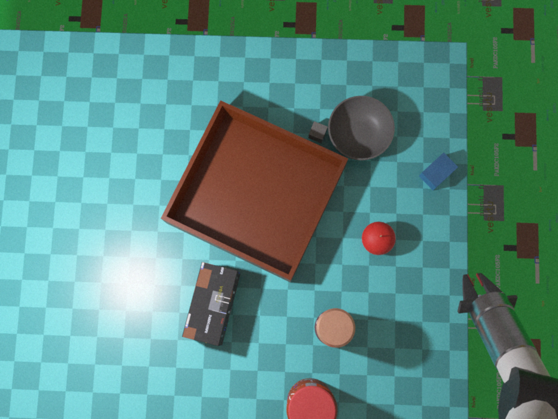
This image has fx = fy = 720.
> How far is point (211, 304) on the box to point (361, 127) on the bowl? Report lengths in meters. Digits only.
0.445
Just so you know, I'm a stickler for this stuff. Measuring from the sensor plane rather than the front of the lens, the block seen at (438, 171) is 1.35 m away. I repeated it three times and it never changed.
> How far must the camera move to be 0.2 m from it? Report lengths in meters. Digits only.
1.15
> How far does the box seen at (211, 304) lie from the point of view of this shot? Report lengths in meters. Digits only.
1.277
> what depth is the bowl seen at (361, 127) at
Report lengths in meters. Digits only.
1.396
